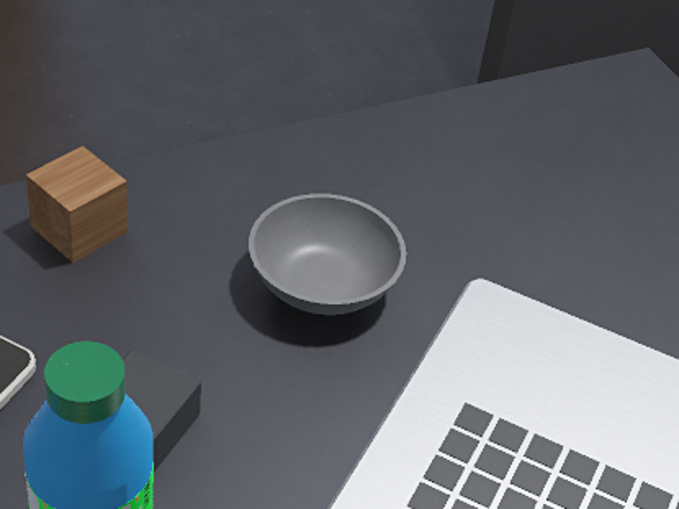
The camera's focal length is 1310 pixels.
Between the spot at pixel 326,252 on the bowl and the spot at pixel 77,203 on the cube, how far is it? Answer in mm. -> 144
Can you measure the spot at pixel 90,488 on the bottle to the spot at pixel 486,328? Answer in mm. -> 275
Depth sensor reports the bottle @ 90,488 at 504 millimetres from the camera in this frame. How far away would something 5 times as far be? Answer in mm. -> 2520
